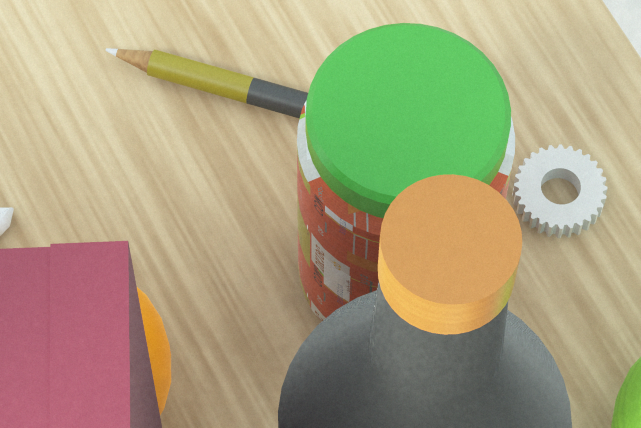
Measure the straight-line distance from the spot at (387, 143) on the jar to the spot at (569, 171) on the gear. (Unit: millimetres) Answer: Looks like 145 millimeters.
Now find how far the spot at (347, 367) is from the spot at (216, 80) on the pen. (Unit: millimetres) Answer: Around 293 millimeters.
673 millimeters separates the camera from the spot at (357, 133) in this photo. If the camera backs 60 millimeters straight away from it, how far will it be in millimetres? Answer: Going by the figure you gave, it's 733 millimeters.
